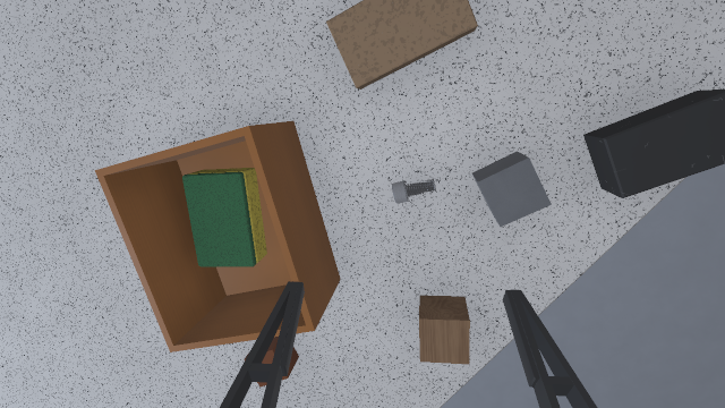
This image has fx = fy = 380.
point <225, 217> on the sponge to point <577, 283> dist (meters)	0.957
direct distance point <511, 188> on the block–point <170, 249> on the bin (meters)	0.29
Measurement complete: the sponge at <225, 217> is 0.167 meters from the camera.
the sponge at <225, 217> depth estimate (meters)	0.167
